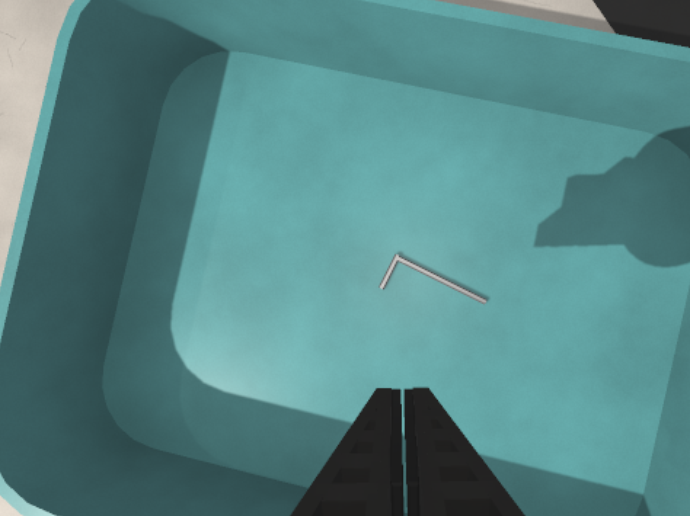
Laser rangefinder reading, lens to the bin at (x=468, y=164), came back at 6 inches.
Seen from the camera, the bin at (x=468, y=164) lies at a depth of 6 inches.
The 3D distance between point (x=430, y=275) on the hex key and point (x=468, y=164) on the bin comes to 1.9 inches.
